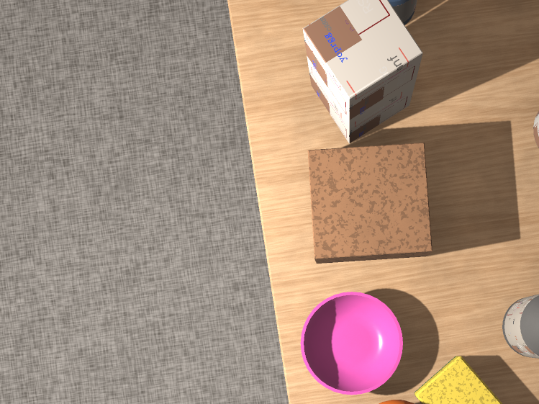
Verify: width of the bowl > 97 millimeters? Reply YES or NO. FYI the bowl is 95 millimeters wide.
NO
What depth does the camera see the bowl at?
Depth: 990 millimeters.
